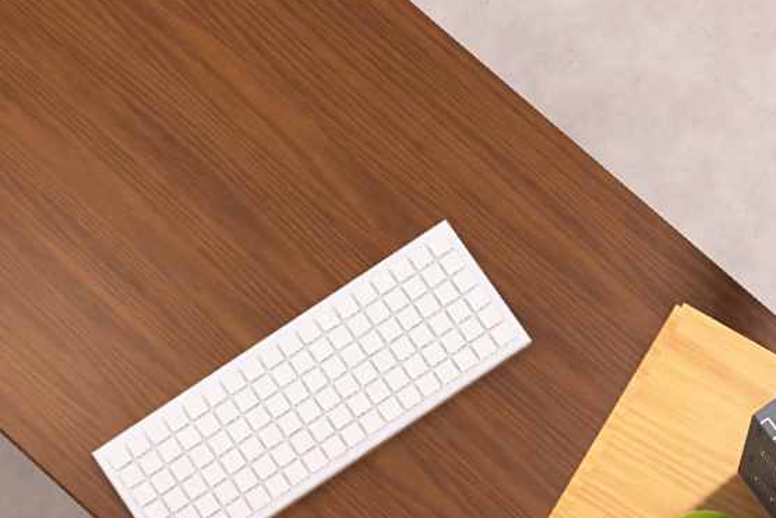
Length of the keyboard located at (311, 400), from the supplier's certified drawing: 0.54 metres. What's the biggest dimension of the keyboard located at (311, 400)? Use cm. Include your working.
Actual span = 54.0 cm (given)
So the length is 54.0 cm.
